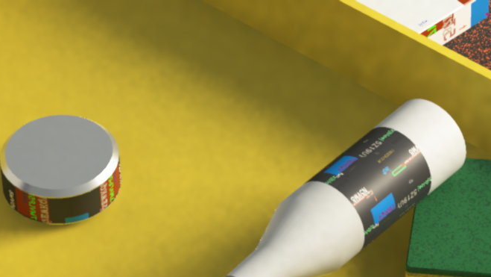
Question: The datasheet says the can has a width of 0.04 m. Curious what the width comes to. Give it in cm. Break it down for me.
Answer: Real span = 4.0 cm, as given
There's nothing to calculate: the width is 4.0 cm.
